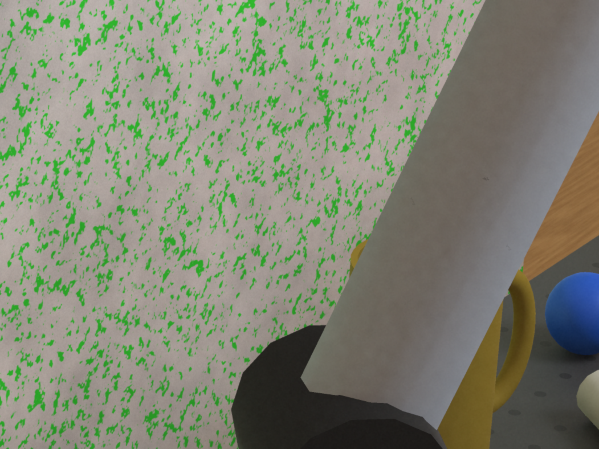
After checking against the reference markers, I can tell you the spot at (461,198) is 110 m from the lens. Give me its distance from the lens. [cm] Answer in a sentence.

I think there's been a mix-up: it looks like 109.8 cm, not 110 m.

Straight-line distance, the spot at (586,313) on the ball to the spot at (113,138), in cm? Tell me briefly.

Roughly 25.9 cm.

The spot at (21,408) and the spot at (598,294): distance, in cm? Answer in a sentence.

I'd say 29.8 cm.

